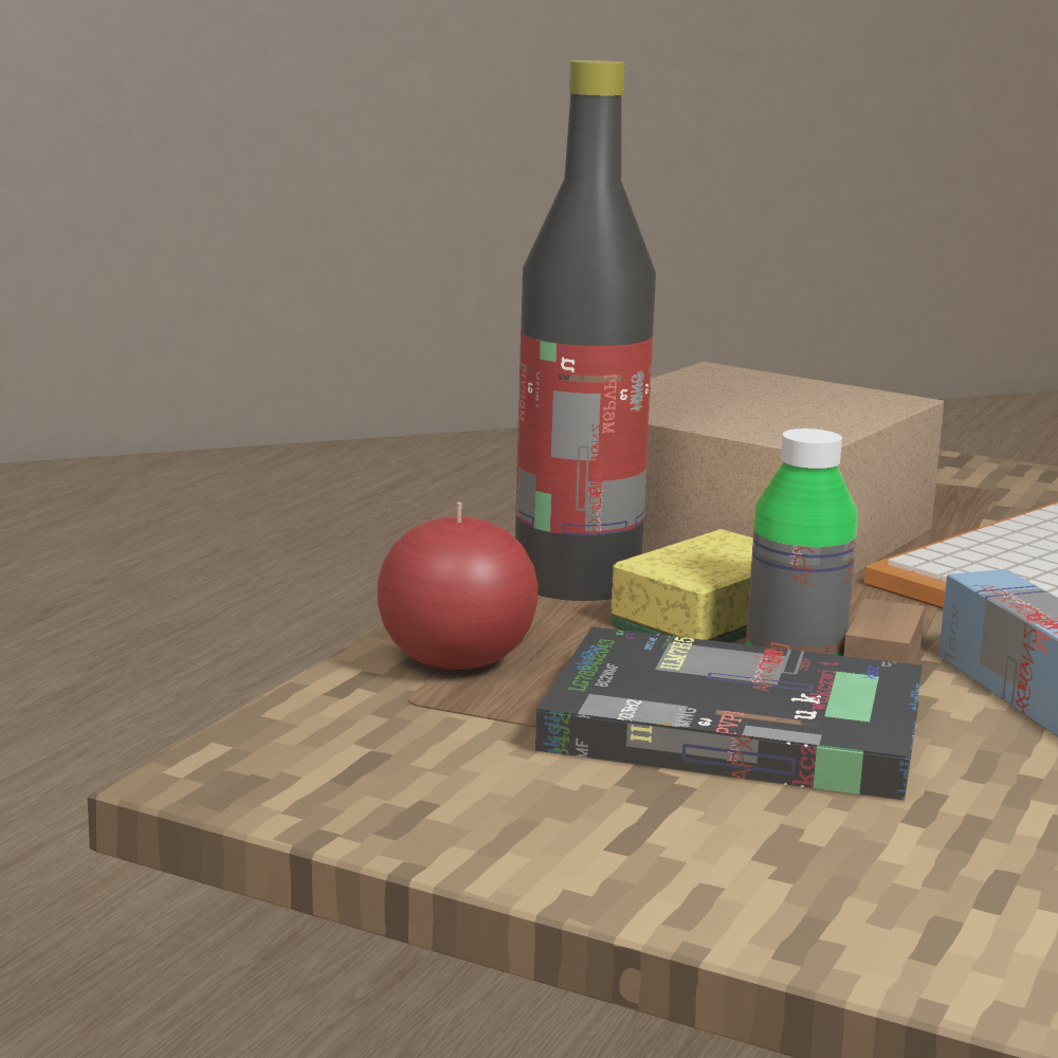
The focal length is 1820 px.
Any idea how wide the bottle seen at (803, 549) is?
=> roughly 5.1 centimetres
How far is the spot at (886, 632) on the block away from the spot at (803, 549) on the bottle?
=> roughly 6.7 centimetres
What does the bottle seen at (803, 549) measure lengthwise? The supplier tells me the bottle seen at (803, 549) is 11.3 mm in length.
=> 11.3 mm can't be right. It looks like about 11.3 centimetres.
